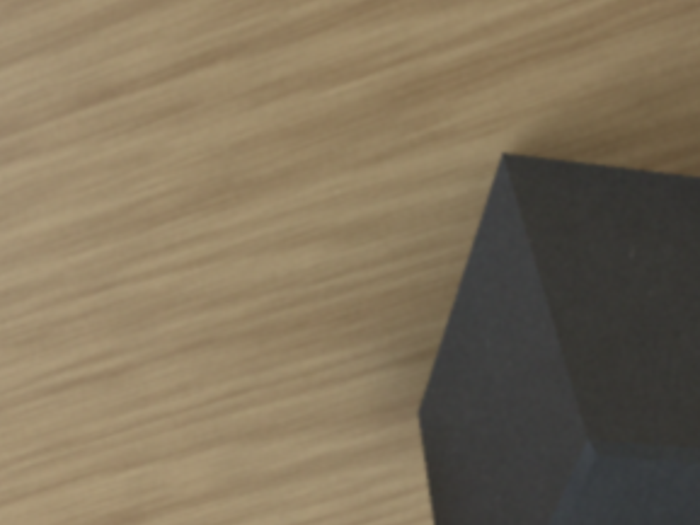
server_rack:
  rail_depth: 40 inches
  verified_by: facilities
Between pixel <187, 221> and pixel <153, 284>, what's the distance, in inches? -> My estimate is 0.4 inches.
